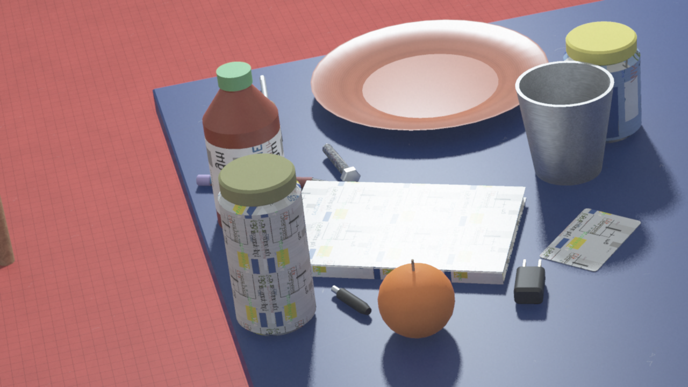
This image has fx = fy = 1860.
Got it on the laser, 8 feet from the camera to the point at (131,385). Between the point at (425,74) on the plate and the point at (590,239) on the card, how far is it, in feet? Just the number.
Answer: 1
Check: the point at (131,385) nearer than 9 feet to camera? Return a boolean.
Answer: True
